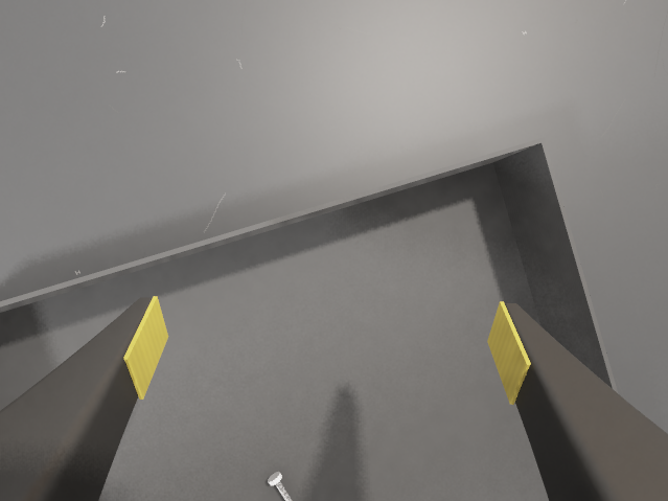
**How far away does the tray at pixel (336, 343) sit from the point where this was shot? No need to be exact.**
23 cm

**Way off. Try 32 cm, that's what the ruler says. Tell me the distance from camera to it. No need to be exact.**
32 cm

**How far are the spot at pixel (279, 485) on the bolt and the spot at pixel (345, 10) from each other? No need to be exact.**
33 cm

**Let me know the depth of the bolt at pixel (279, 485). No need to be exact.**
31 cm

